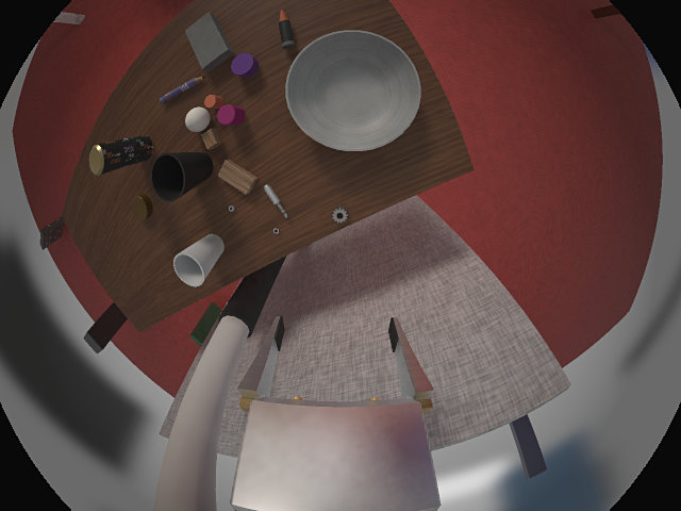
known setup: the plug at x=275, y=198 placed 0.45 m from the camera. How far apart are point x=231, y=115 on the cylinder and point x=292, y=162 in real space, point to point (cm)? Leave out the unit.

15.6

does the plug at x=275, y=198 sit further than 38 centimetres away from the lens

yes

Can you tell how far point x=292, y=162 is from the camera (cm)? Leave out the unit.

42.9

